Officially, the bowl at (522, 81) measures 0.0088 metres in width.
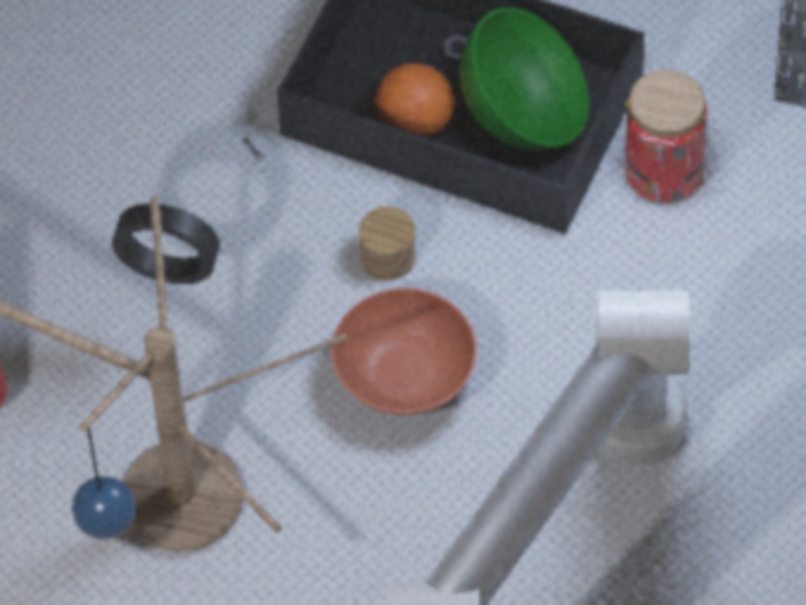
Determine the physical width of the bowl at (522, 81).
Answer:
About 0.14 metres, going by the photo. Is 0.0088 metres a typo?
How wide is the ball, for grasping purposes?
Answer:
0.05 metres
